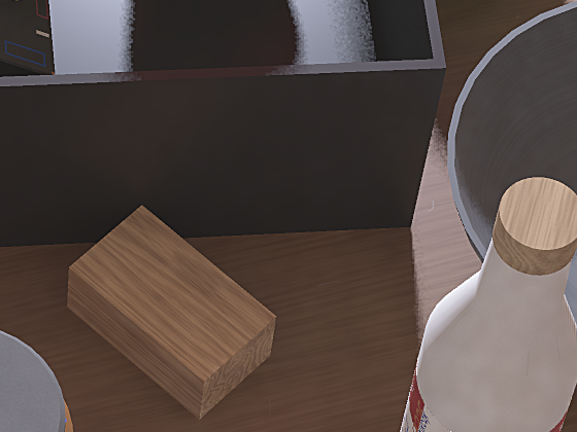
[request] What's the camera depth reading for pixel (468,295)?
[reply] 1.116 m from the camera.
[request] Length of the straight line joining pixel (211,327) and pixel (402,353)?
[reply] It comes to 0.089 m.
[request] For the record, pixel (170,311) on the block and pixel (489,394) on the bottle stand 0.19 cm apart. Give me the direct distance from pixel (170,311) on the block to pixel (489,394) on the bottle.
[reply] About 0.188 m, going by the photo. Is 0.19 cm a typo?
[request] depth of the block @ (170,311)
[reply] The depth is 1.264 m.
